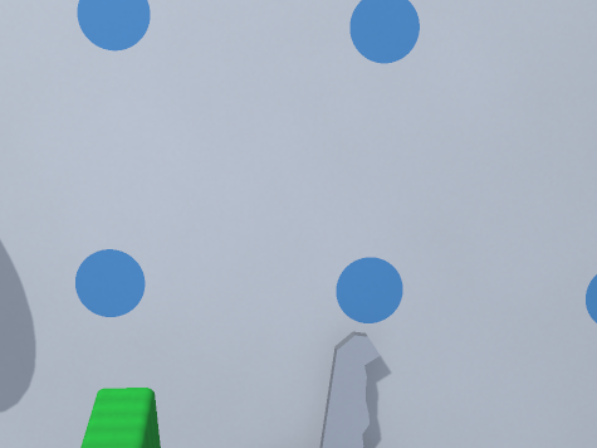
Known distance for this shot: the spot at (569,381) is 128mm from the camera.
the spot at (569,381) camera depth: 128mm
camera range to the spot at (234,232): 119mm
